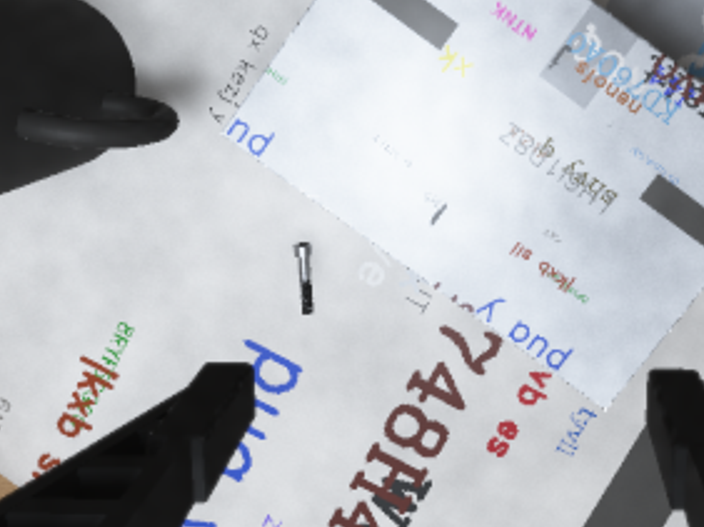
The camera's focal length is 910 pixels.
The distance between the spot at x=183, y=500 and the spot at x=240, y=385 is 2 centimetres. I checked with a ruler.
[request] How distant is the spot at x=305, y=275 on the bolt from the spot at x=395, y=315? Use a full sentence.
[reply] Measured in 3D, the distance from the spot at x=305, y=275 on the bolt to the spot at x=395, y=315 is 4 centimetres.
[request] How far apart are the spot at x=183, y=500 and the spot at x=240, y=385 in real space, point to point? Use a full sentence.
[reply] Measured point to point, the spot at x=183, y=500 and the spot at x=240, y=385 are 2 centimetres apart.
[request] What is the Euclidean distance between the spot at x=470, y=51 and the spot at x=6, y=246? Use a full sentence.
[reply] As the crow flies, the spot at x=470, y=51 to the spot at x=6, y=246 is 20 centimetres.
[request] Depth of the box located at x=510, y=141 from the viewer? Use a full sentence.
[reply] Measured from the camera, the box located at x=510, y=141 is 28 centimetres away.
